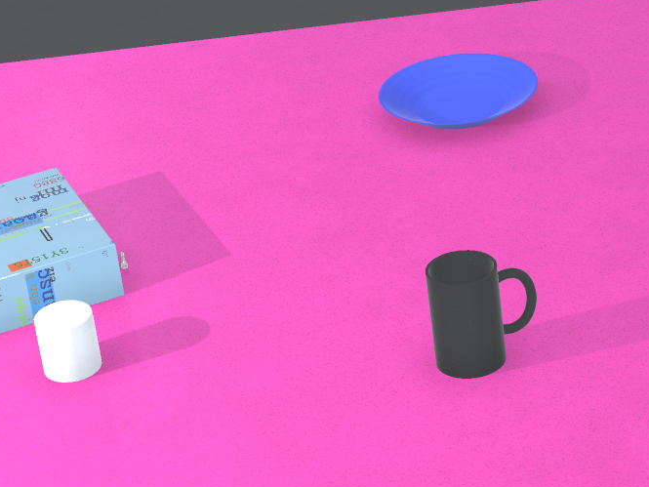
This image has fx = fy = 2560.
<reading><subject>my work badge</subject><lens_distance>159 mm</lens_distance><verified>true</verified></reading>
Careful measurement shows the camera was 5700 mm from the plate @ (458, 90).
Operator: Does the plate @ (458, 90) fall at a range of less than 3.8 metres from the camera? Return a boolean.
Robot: false
